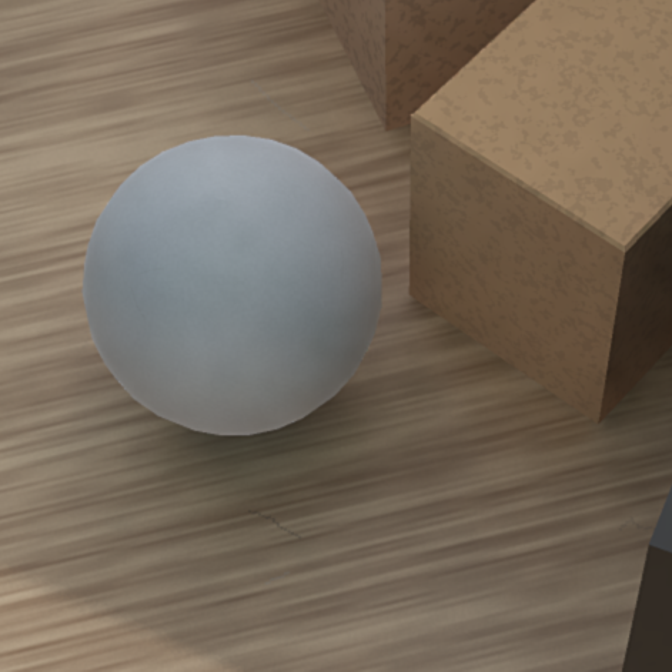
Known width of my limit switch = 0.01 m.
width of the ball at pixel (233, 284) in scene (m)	0.064
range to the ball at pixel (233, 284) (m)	0.434
